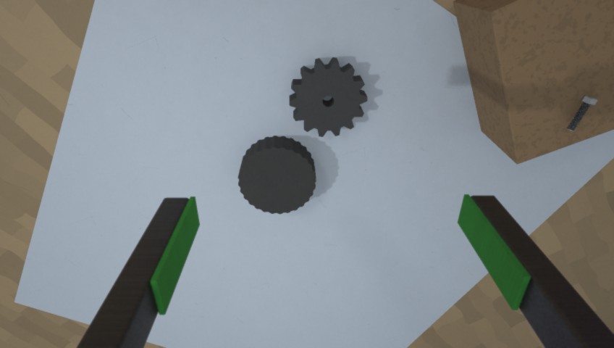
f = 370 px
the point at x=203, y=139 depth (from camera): 10 in
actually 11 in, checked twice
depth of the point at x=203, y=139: 11 in
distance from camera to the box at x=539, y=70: 8 in
